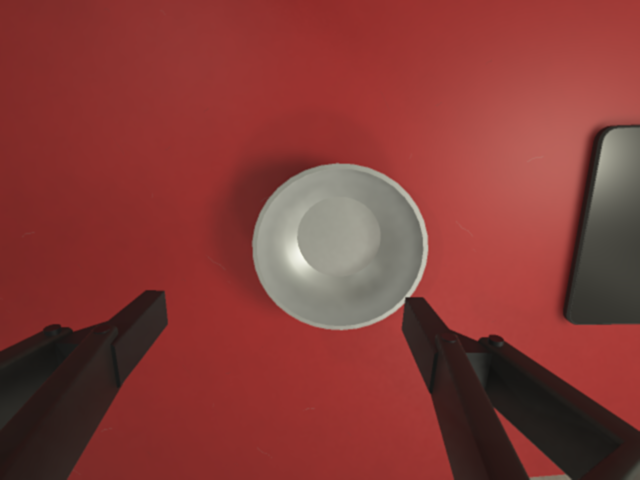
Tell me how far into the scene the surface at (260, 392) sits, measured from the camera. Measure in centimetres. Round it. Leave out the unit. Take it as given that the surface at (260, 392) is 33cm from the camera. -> 33
